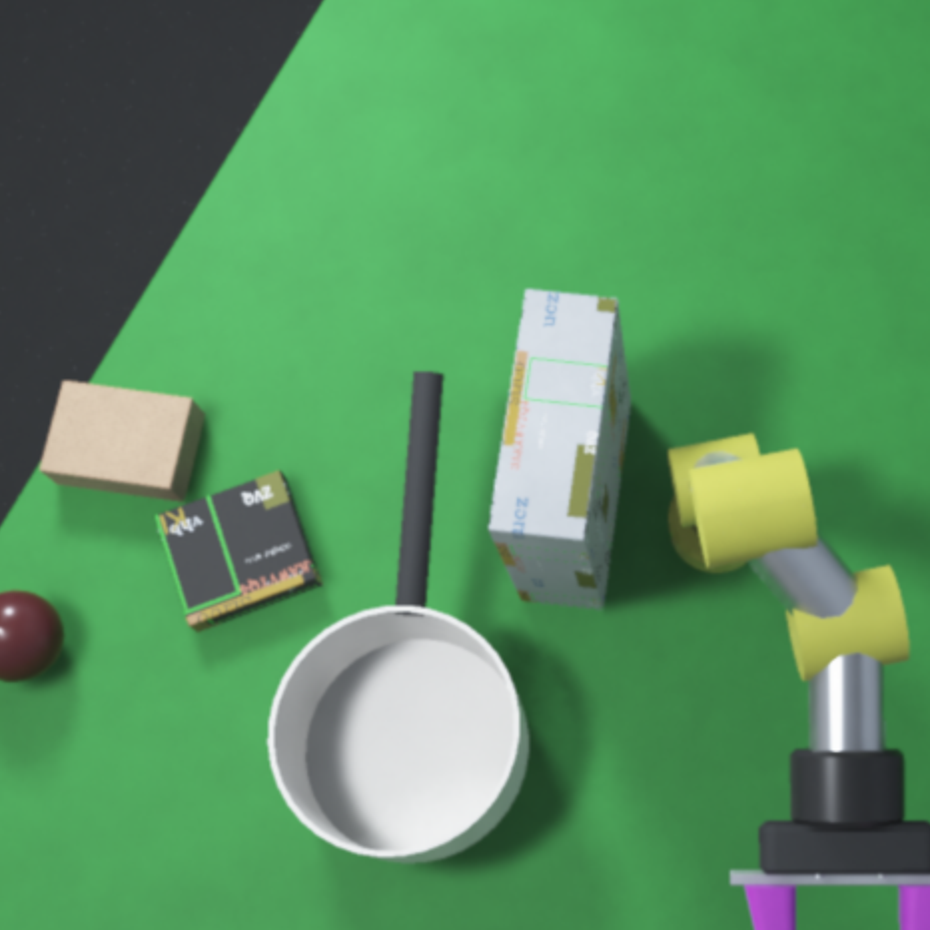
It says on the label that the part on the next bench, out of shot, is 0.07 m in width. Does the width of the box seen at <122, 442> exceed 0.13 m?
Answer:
no
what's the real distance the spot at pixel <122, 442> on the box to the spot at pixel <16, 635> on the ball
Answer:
about 0.16 m
